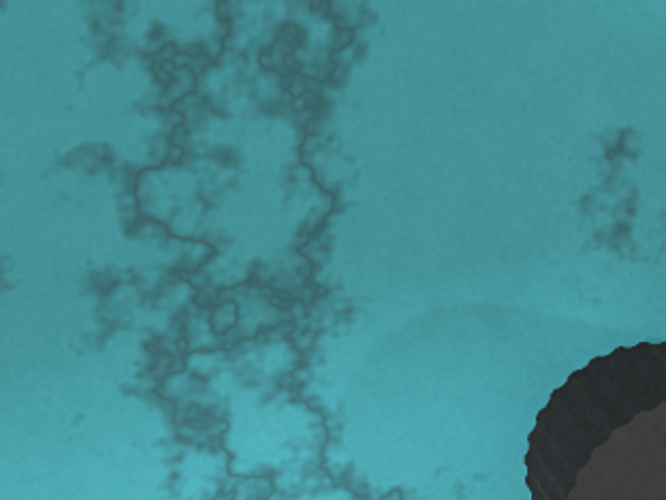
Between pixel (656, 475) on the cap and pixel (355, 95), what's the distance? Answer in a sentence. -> The straight-line distance between pixel (656, 475) on the cap and pixel (355, 95) is 64 mm.
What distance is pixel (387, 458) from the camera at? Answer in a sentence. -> Measured from the camera, pixel (387, 458) is 217 mm away.
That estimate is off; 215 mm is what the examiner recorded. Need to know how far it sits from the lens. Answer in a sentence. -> The camera is separated from pixel (387, 458) by 215 mm.
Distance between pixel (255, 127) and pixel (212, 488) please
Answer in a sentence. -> The straight-line distance between pixel (255, 127) and pixel (212, 488) is 50 mm.
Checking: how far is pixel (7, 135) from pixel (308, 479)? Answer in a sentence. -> The distance from pixel (7, 135) to pixel (308, 479) is 62 mm.
